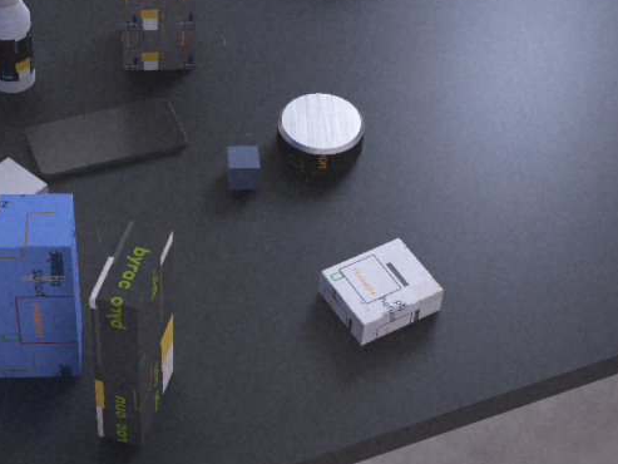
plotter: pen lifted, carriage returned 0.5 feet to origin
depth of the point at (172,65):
5.5 feet
